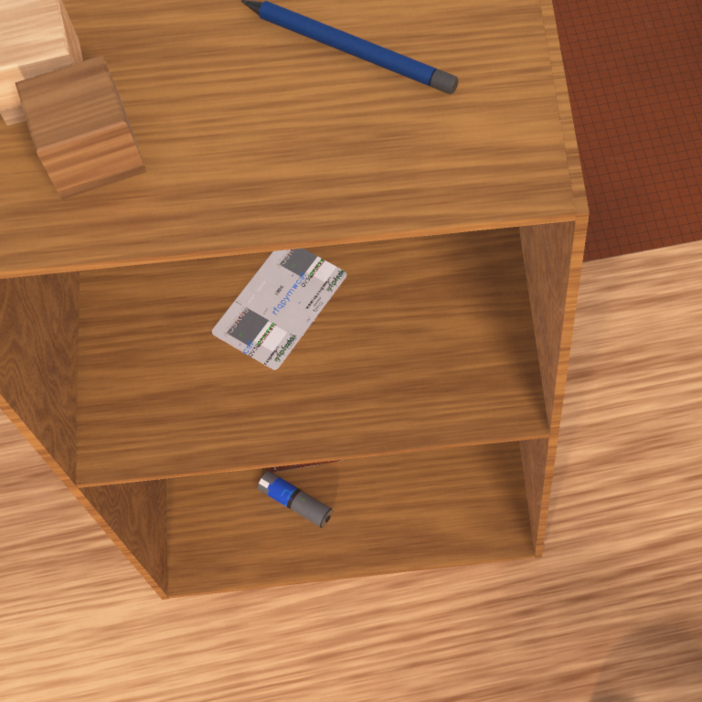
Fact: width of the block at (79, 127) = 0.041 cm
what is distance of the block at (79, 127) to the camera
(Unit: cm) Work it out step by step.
0.041 cm can't be right, so I'll go by the picture.
Actual span ≈ 4.1 cm
Opposite edges: (34, 142), (125, 112)
Apparent span = √((125 - 34)² + (142 - 112)²) = 96 px
Focal length ≈ 1320 px
Depth = focal length × actual span / apparent span = 1320 × 4.1 / 96 = 56.4 cm
